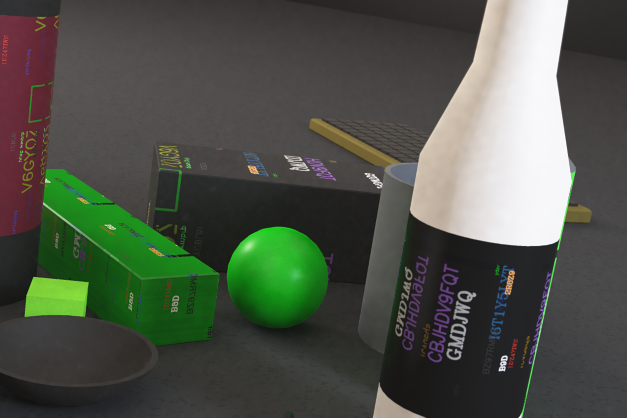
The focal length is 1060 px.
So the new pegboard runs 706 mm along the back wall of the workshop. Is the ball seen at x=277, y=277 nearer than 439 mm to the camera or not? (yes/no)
No.

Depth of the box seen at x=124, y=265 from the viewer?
About 544 mm.

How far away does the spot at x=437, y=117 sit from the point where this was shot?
About 1471 mm.

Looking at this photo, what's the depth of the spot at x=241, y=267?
I'd estimate 573 mm.

